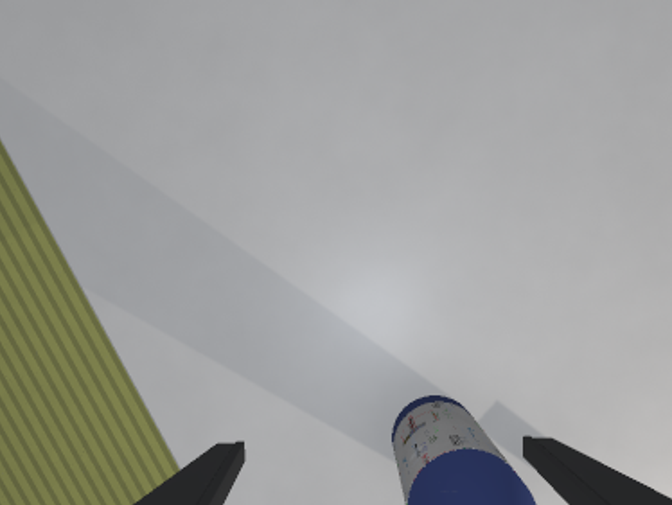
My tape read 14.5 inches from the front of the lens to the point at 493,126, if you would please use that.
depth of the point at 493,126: 14.5 inches.
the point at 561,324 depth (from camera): 14.3 inches.
